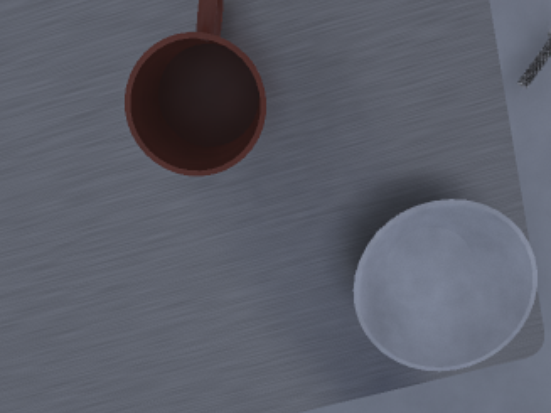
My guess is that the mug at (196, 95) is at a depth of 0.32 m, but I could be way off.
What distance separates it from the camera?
About 0.405 m.

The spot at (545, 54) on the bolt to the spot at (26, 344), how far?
About 0.418 m.

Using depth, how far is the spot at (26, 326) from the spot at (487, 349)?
About 0.333 m.

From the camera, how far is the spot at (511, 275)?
About 0.421 m.

